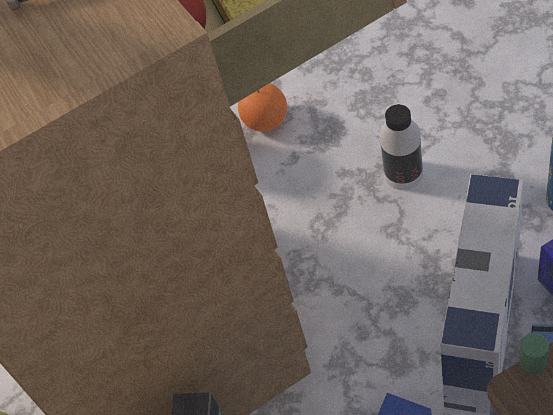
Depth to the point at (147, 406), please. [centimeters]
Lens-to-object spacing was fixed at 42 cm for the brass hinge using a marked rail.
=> Along the camera's viewing axis, the point at (147, 406) is 101.3 cm out.
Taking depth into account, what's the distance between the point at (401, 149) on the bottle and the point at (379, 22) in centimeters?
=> Going straight from the point at (401, 149) on the bottle to the point at (379, 22) covers 30.3 cm.
